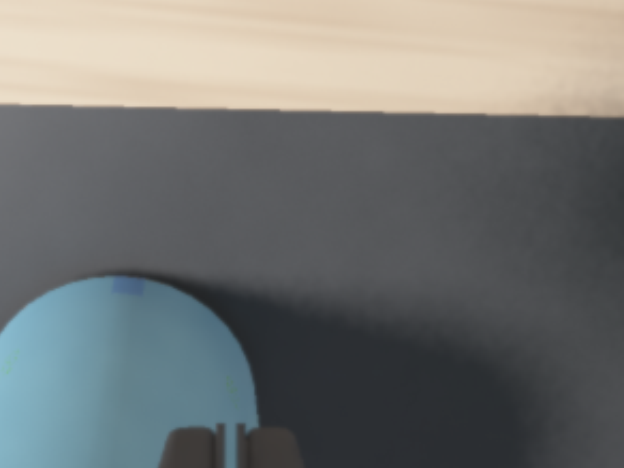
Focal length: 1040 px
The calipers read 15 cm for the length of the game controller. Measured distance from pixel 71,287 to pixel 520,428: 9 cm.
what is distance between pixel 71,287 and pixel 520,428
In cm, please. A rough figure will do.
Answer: 9 cm.
